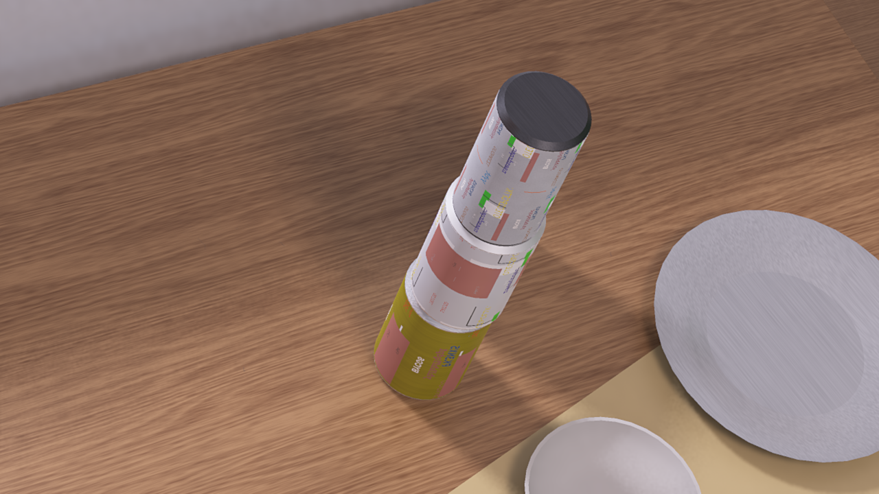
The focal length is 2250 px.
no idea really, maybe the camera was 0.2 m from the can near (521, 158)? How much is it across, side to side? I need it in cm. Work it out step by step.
Distance ≈ 151.2 cm
Edges: (478, 137), (564, 180)
Size in the image = √((564 - 478)² + (180 - 137)²) = 96 px
Physical size = distance · size in the image / focal length = 151.2 · 96 / 2250 = 6.5 cm
